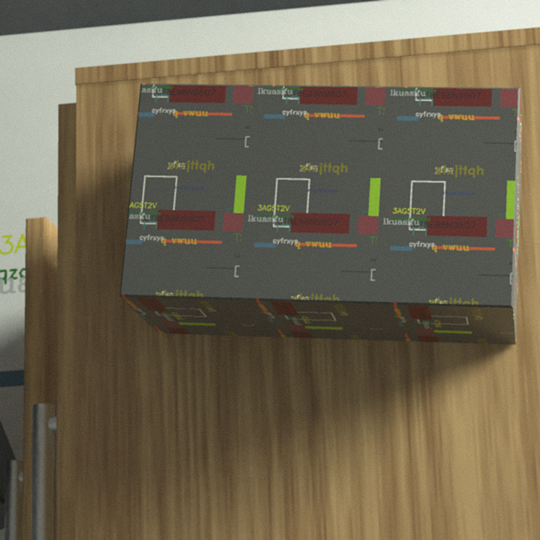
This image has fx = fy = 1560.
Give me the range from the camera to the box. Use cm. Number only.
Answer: 62.1
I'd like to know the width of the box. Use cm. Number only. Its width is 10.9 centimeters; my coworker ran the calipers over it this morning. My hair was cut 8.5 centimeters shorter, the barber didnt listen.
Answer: 10.9
